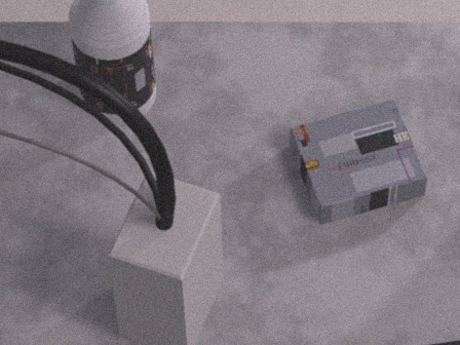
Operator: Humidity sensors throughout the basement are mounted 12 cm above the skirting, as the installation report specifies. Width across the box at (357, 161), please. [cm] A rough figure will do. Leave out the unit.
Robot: 9
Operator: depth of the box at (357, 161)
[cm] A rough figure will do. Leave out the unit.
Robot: 150
